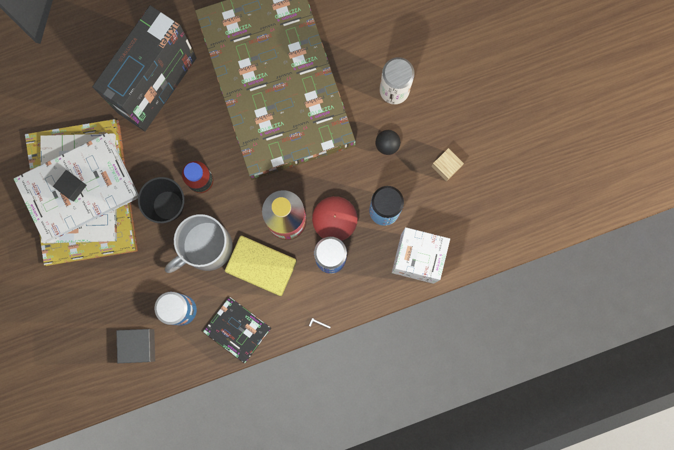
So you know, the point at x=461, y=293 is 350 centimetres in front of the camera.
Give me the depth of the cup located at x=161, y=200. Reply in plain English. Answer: The depth is 244 centimetres.
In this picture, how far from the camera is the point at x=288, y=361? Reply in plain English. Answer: The depth is 348 centimetres.
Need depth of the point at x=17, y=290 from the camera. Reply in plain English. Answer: It's 242 centimetres away.
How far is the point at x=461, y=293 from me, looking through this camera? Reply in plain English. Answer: 350 centimetres, going by the figure you gave.
